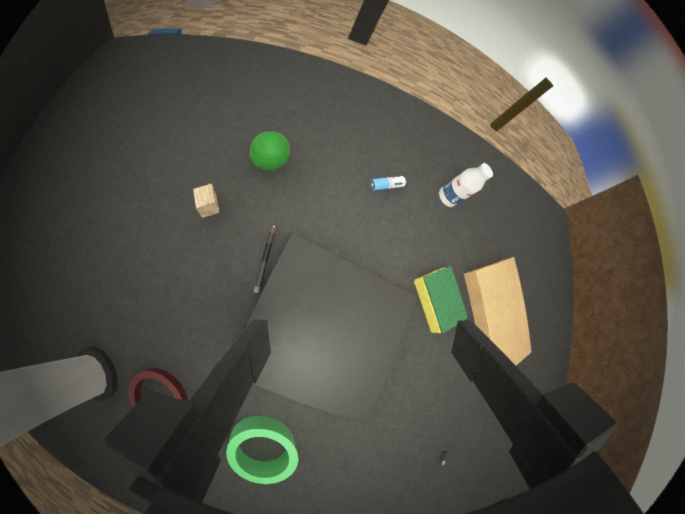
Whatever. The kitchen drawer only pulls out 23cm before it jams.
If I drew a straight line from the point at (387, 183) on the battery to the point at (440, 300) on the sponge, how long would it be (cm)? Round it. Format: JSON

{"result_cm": 23}

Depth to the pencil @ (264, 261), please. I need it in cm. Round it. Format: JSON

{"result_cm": 35}

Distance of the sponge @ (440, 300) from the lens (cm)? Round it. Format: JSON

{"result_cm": 40}

